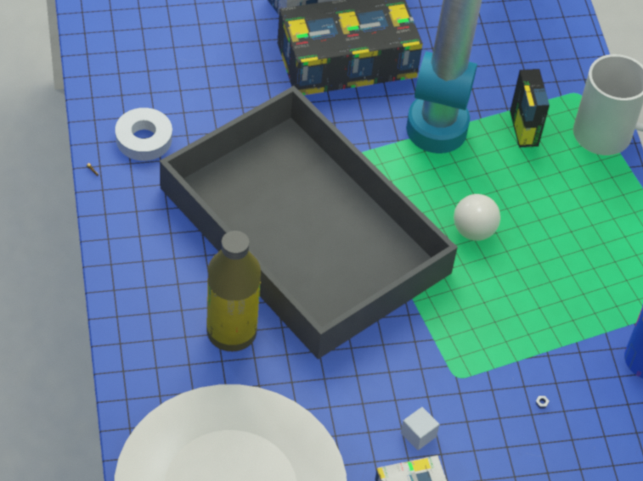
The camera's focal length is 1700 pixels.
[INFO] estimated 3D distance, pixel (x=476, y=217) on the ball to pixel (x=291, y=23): 0.37 metres
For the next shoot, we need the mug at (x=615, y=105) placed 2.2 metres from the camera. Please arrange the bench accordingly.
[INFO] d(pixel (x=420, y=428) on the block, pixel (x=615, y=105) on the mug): 0.51 metres
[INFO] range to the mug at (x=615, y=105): 2.12 metres
